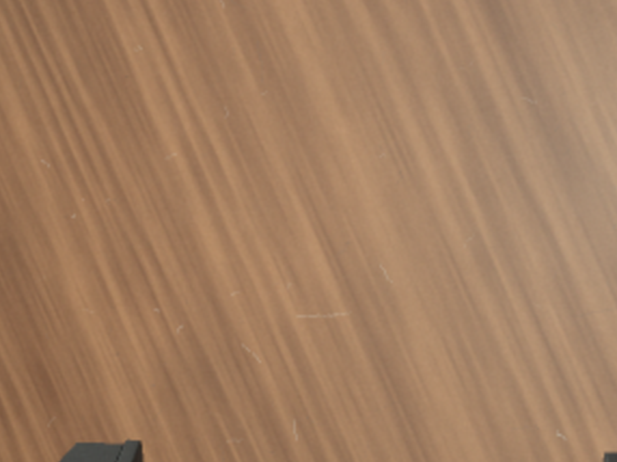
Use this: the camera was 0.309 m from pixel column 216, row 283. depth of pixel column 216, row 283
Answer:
0.309 m.
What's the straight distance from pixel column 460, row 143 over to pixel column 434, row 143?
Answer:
0.007 m.
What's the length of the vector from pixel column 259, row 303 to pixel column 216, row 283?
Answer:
0.015 m.
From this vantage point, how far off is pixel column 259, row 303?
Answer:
0.304 m.
